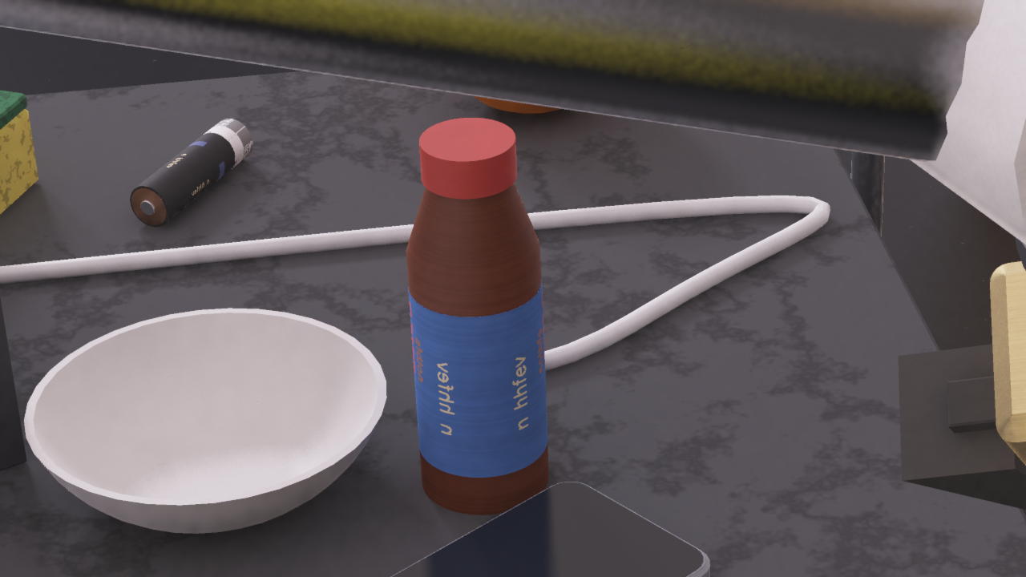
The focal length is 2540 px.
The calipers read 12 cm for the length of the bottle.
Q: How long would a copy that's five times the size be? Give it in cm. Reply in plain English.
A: That would be 60 cm.
